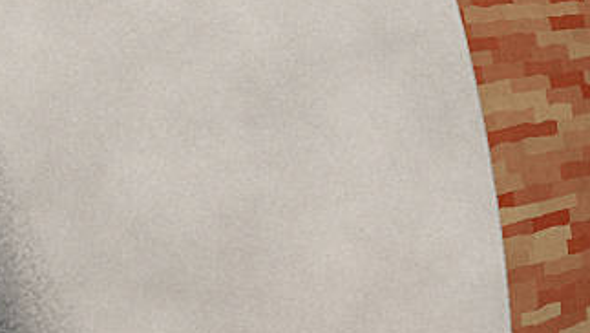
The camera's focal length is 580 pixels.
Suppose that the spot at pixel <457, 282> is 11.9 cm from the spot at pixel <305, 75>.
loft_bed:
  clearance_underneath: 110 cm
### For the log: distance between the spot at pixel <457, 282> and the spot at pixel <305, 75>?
11.9 cm

